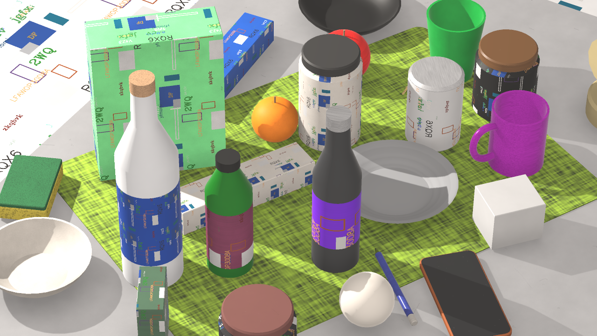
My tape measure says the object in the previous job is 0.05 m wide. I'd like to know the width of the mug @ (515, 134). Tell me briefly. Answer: About 0.09 m.
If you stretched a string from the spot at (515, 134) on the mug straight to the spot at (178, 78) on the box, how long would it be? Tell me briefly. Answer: Roughly 0.44 m.
